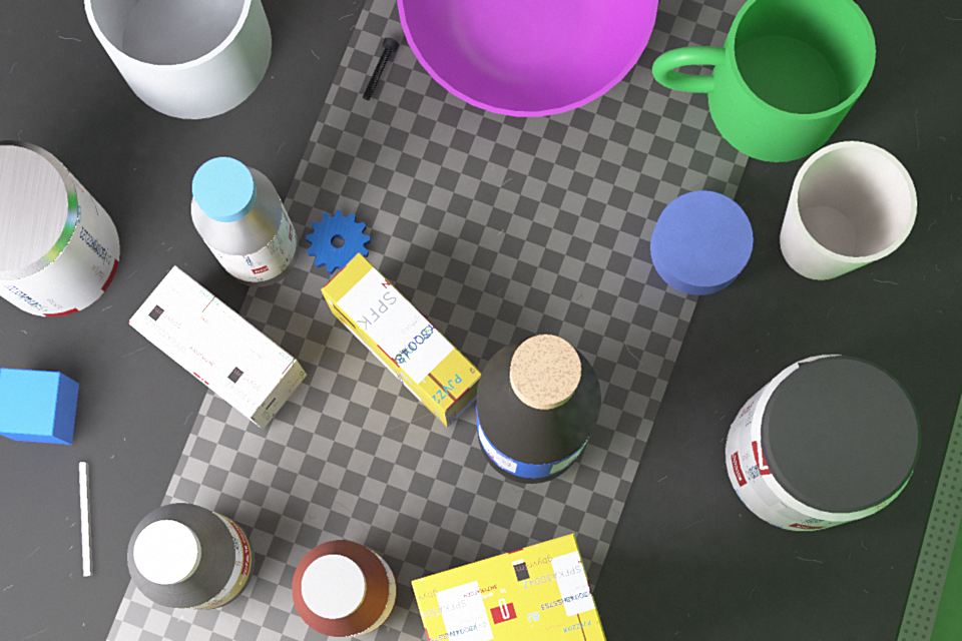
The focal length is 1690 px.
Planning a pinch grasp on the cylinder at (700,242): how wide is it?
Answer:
54 mm
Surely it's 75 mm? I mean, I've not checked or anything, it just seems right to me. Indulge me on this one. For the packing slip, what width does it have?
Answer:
54 mm
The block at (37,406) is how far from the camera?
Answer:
907 mm
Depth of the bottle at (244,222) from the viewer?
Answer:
849 mm
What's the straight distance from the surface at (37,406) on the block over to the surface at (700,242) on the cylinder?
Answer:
373 mm
